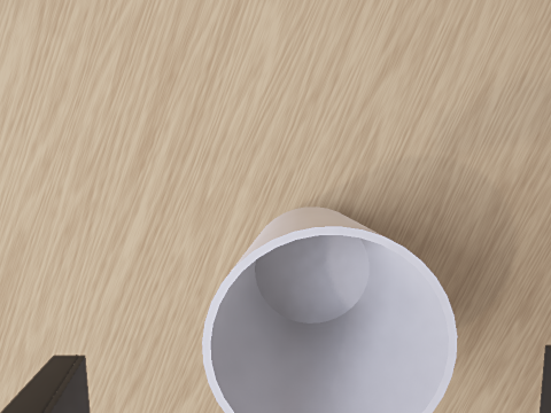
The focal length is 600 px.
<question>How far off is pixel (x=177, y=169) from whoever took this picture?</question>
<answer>Approximately 11.6 in.</answer>
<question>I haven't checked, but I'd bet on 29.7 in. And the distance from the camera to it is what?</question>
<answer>Approximately 11.6 in.</answer>
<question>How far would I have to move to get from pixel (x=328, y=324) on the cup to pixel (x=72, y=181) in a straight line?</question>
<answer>Approximately 5.8 in.</answer>
